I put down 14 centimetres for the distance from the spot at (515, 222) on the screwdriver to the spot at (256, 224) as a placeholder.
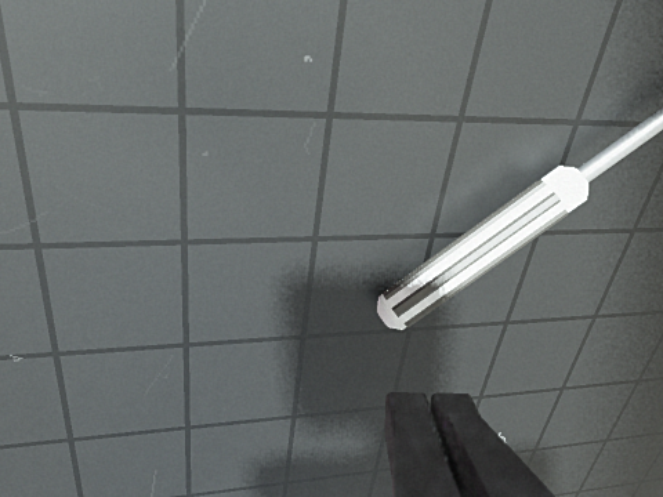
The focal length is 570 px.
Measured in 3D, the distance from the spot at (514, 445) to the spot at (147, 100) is 21 centimetres.
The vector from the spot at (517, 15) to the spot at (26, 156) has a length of 13 centimetres.
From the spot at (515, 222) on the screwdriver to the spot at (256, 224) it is 8 centimetres.
